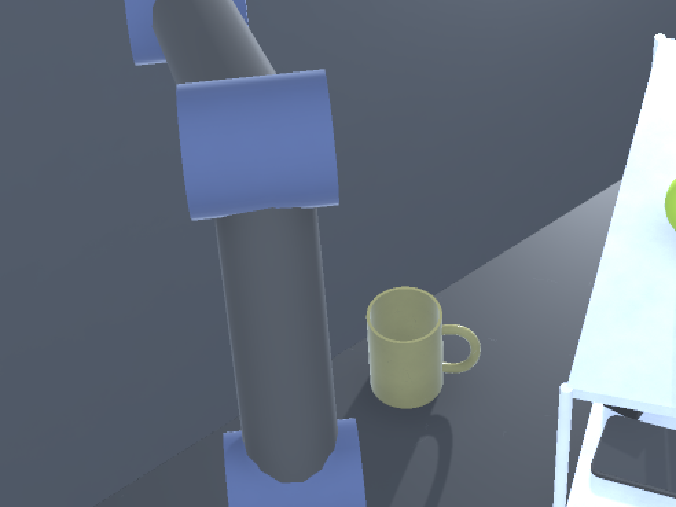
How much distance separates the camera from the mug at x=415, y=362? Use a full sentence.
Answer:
The camera depth at the mug at x=415, y=362 is 1.76m.
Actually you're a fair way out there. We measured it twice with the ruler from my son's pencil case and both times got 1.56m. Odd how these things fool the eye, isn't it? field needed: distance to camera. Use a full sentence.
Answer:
The mug at x=415, y=362 has a depth from the camera of 1.56m.
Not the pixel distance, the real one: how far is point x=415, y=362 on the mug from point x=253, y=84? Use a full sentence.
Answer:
In the real scene, point x=415, y=362 on the mug and point x=253, y=84 are separated by 0.43m, point to point.
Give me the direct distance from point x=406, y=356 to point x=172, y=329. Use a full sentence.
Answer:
The distance from point x=406, y=356 to point x=172, y=329 is 0.45m.
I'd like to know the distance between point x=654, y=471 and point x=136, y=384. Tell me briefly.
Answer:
Straight-line distance, point x=654, y=471 to point x=136, y=384: 0.64m.
